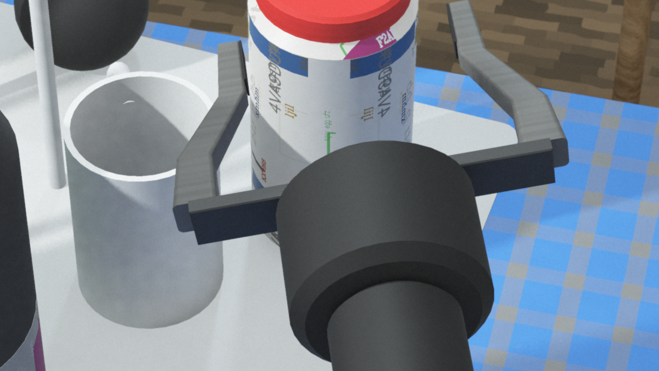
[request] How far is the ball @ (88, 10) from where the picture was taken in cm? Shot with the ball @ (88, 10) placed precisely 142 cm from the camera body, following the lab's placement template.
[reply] That's given as 142 cm.
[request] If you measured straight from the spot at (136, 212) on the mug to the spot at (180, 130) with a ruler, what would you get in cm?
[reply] 7.7 cm
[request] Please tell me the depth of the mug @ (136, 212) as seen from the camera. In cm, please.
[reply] The depth is 126.9 cm.
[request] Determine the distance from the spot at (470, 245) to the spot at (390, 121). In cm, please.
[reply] 30.7 cm
